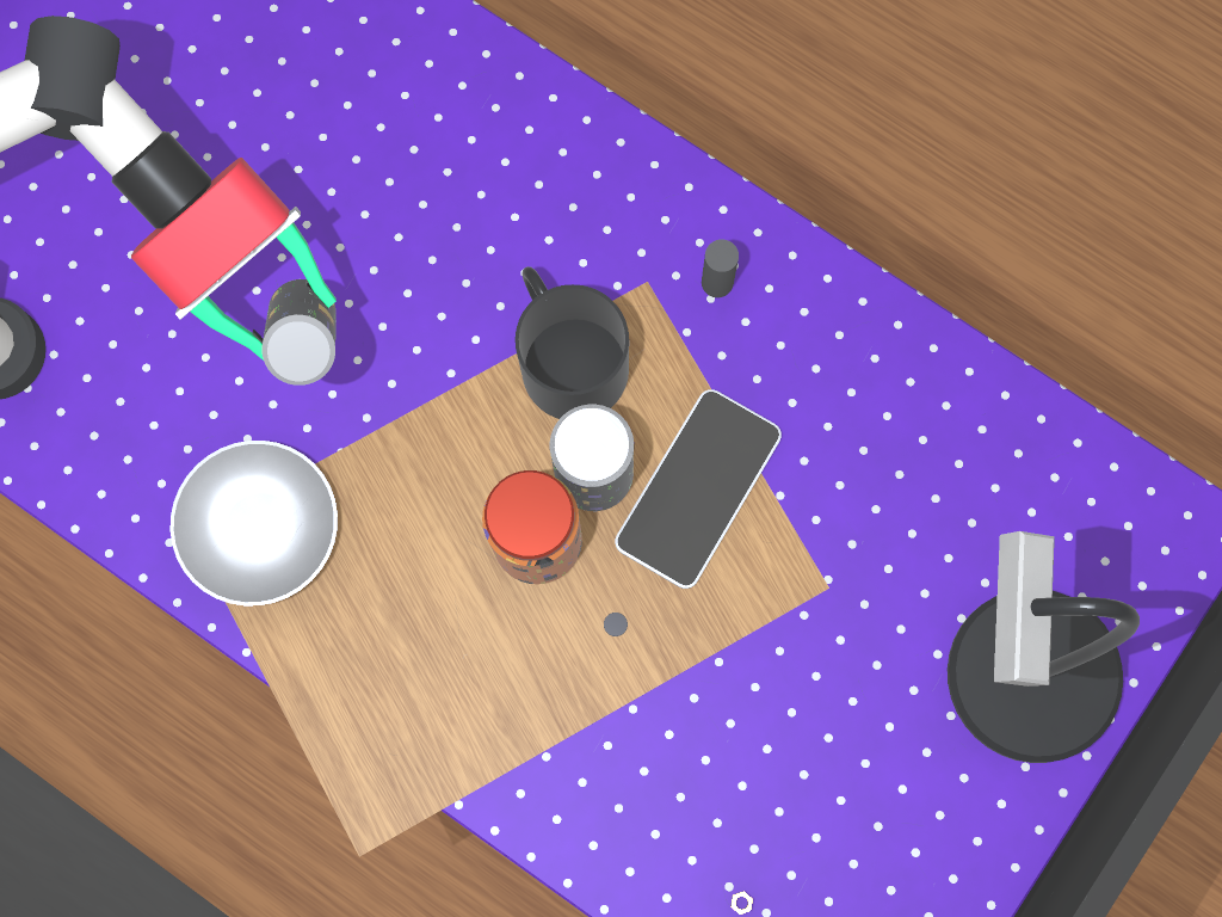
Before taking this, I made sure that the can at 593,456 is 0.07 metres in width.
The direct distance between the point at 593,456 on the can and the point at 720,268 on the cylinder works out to 0.22 metres.
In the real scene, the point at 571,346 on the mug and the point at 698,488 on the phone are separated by 0.18 metres, point to point.
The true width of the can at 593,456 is 0.07 metres.
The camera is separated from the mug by 1.74 metres.
